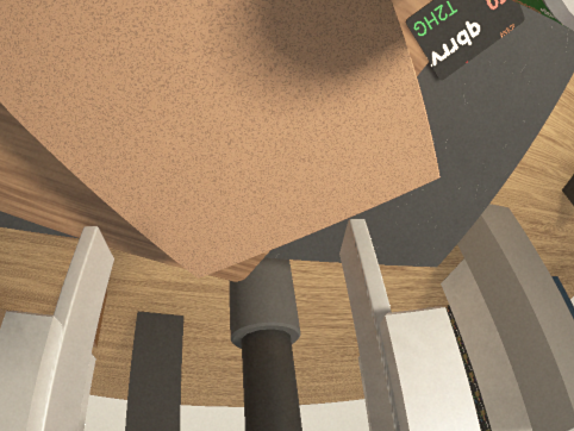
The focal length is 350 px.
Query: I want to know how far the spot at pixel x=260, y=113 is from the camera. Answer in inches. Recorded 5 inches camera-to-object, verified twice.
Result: 5 inches.
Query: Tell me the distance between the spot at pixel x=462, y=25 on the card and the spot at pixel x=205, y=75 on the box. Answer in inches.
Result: Approx. 5.4 inches.
